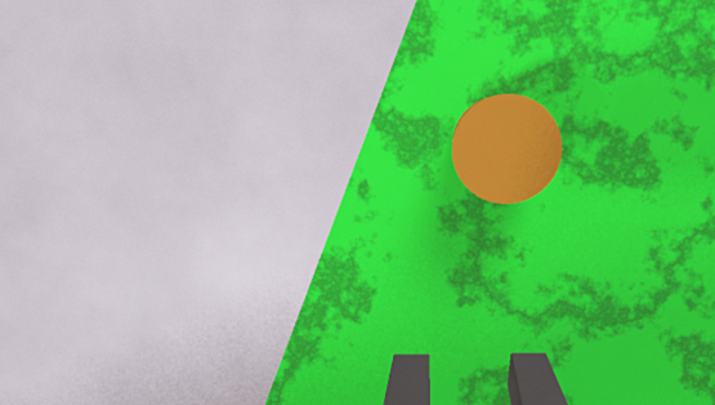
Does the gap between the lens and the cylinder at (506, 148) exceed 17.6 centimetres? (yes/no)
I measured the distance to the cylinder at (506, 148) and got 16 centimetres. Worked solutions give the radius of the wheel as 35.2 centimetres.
no

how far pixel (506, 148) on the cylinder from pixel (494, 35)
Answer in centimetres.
5.2 centimetres

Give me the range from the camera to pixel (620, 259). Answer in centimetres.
19.1 centimetres

